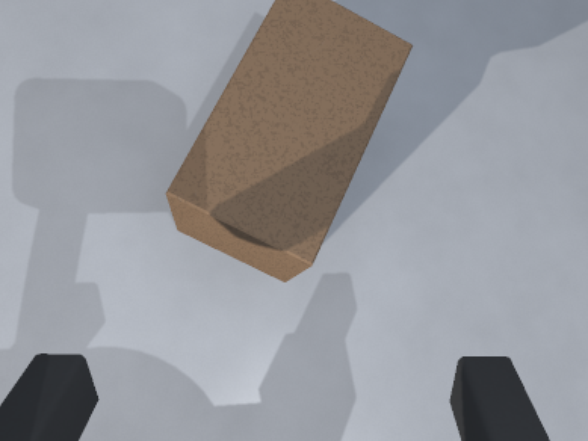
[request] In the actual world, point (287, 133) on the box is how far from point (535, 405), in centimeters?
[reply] 18.6 cm
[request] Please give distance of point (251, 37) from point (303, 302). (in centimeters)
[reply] 14 cm
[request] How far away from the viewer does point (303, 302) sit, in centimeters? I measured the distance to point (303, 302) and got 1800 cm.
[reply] 1800 cm can't be right. It looks like about 22.9 cm.
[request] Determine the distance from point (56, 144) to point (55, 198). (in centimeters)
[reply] 2.6 cm
